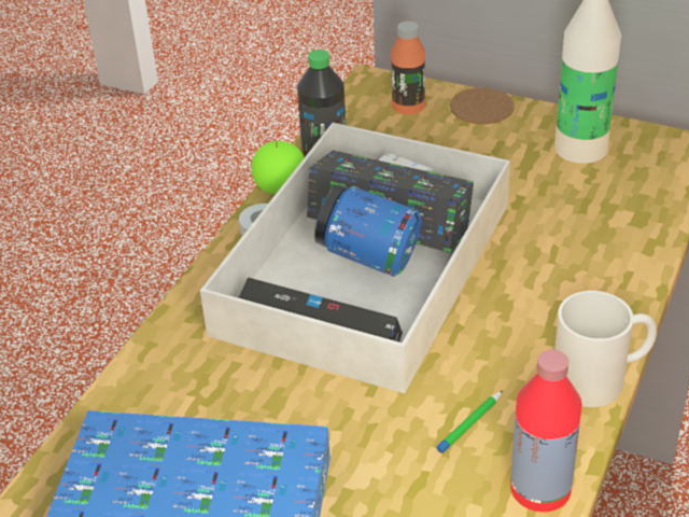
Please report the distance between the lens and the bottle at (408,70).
Depth: 5.9 feet.
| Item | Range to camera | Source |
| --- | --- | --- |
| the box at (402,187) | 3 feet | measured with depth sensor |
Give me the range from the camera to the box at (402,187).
That's 3 feet.
